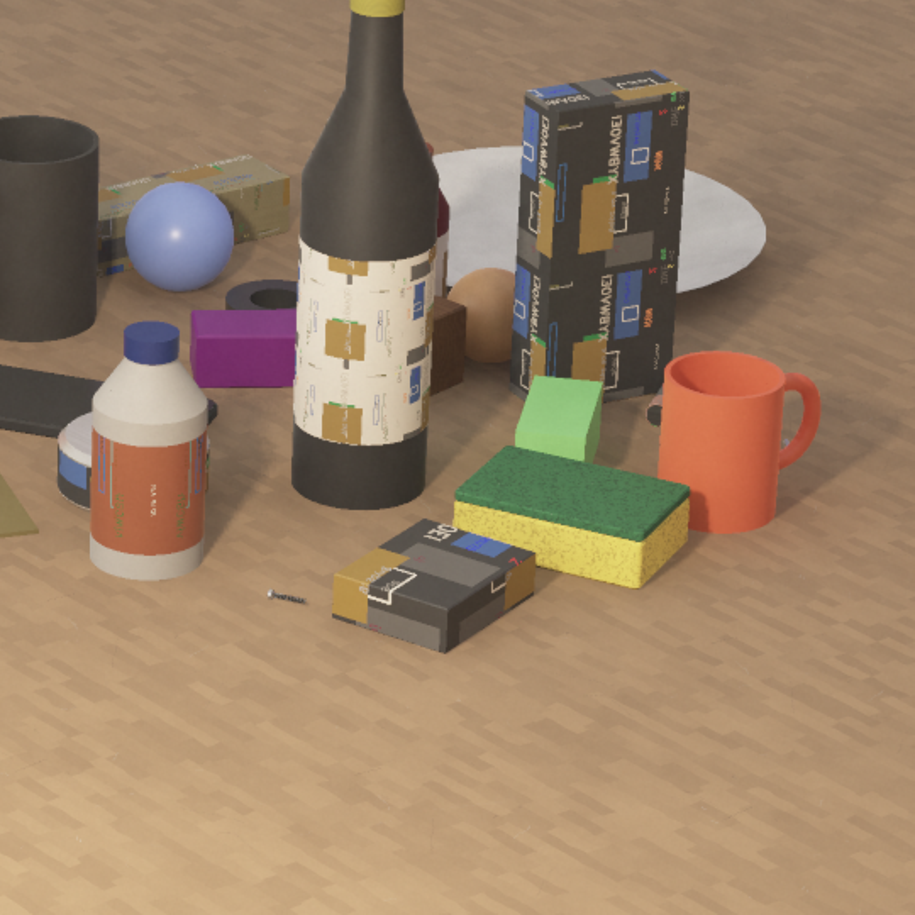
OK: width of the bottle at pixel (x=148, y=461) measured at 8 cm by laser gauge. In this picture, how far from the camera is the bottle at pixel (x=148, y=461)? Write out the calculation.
Physical size = 8.0 cm (from the question)
Edge pixels: (91, 449), (205, 452)
Size in the image = sqrt((205 - 91)**2 + (452 - 449)**2) = 114 px
Focal length ~ 5350 px
Depth = focal length * physical size / size in the image = 5350 * 8.0 / 114 = 375.4 cm
